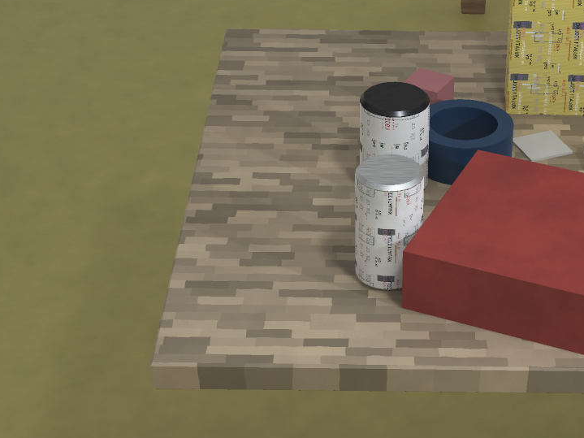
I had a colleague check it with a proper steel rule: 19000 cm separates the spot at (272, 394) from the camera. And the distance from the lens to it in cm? 19000 cm can't be right. It looks like about 238 cm.
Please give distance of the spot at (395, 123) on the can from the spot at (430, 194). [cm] about 11 cm
